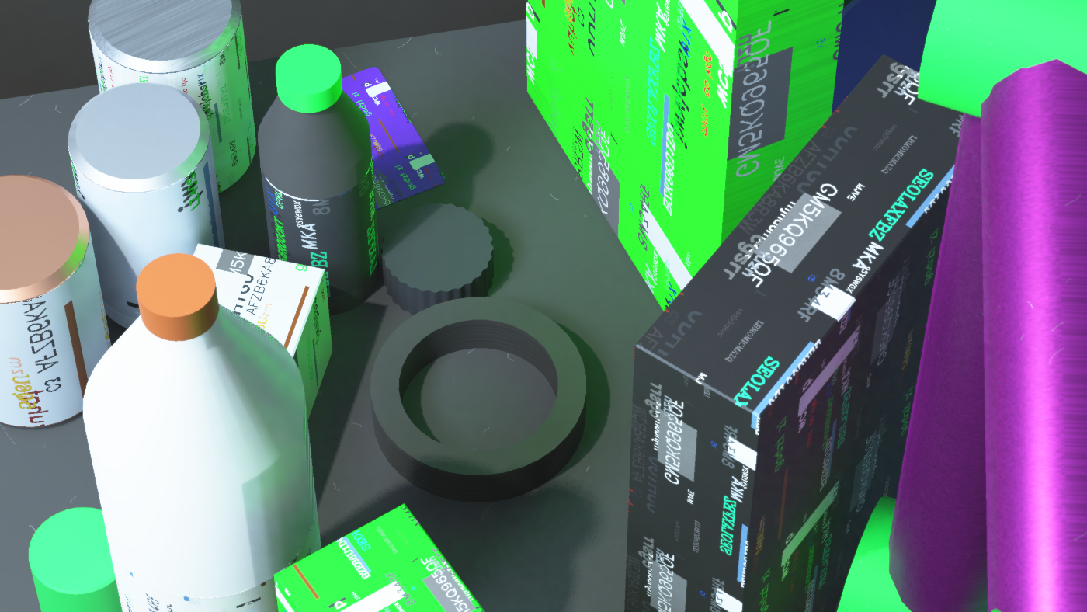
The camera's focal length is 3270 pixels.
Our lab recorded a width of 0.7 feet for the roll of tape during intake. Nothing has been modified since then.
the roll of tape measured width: 0.7 feet
